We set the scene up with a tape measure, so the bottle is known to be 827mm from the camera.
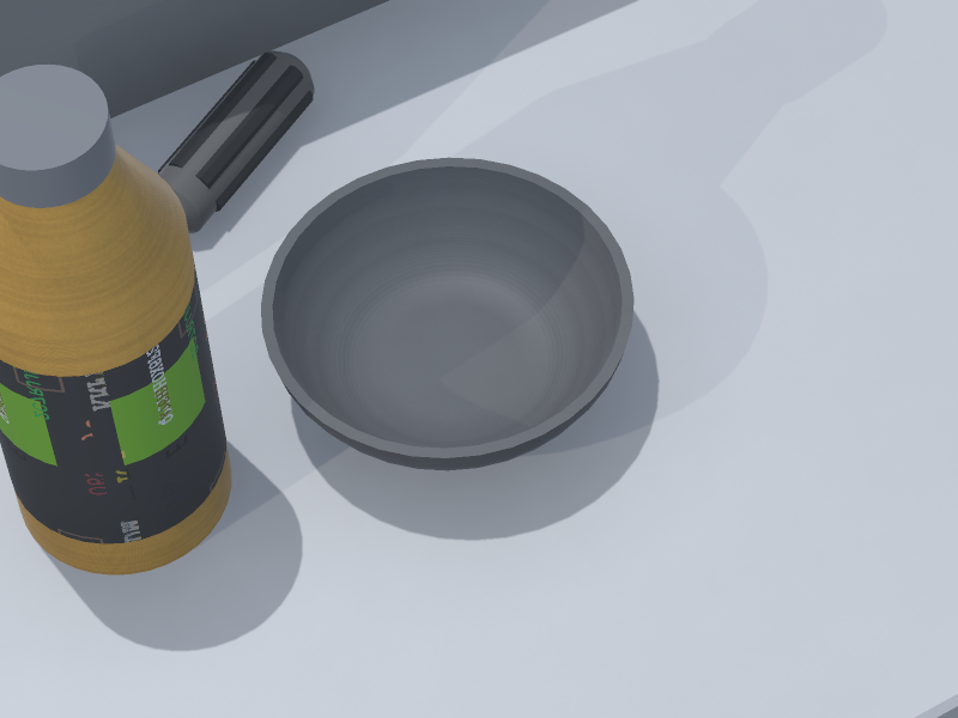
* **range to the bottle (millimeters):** 827
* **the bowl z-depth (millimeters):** 974
